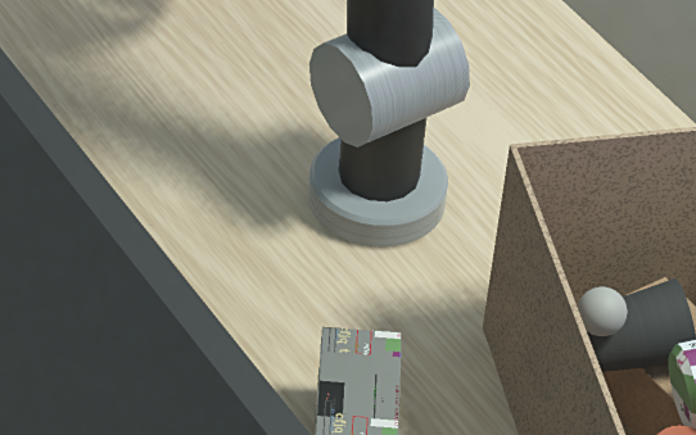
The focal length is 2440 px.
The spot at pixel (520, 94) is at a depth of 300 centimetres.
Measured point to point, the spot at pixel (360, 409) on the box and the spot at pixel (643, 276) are 40 centimetres apart.
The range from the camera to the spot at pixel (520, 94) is 300 centimetres.
